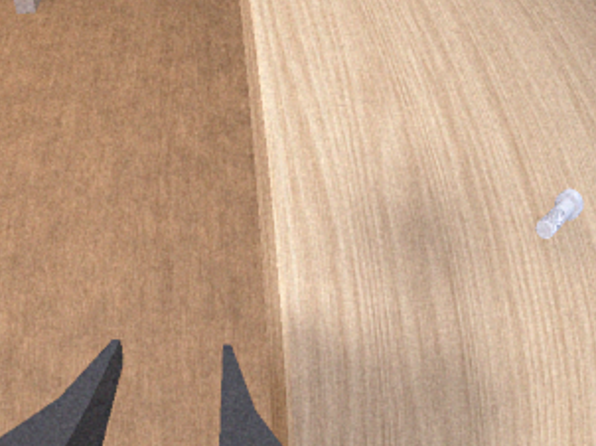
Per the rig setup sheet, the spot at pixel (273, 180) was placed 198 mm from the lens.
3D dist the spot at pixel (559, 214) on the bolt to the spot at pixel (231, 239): 793 mm
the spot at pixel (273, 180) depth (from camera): 198 mm
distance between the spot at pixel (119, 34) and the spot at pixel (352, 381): 1235 mm
